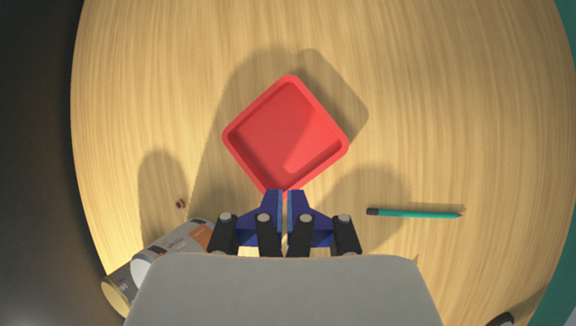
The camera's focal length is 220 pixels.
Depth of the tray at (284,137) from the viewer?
The z-distance from the camera to the tray at (284,137) is 22.4 centimetres.

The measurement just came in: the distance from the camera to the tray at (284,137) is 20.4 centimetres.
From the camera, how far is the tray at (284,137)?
The tray at (284,137) is at a depth of 20.4 centimetres.

